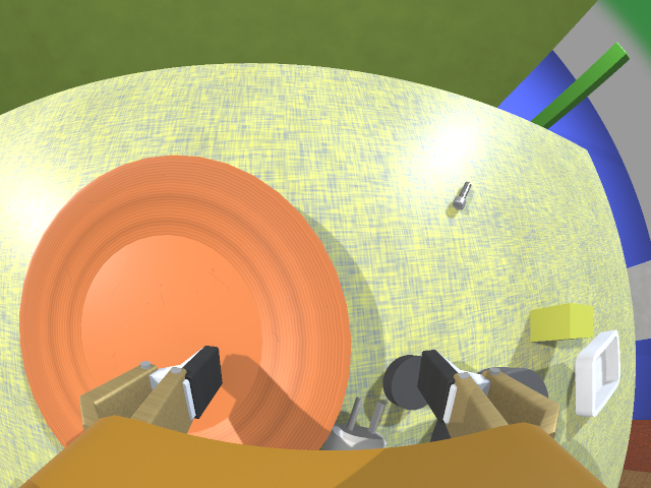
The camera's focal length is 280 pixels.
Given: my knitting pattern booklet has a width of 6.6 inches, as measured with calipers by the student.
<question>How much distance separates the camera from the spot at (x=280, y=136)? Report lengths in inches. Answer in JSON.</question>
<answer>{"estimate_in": 7}</answer>
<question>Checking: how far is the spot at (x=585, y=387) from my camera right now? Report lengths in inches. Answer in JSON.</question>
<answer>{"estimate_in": 6.3}</answer>
